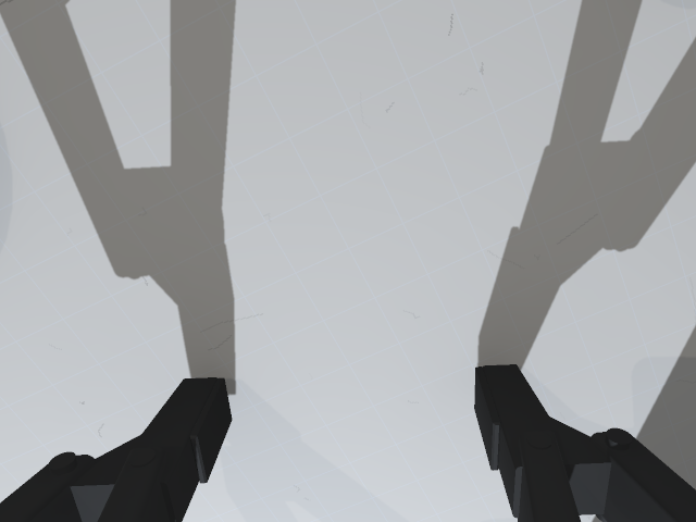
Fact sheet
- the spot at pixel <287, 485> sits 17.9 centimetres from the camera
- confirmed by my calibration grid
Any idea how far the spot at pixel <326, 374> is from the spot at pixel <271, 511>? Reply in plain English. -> 5.9 centimetres
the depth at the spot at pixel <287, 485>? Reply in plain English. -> It's 17.9 centimetres, as stated.
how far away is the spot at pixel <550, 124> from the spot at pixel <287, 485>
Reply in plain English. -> Straight line: 14.2 centimetres.
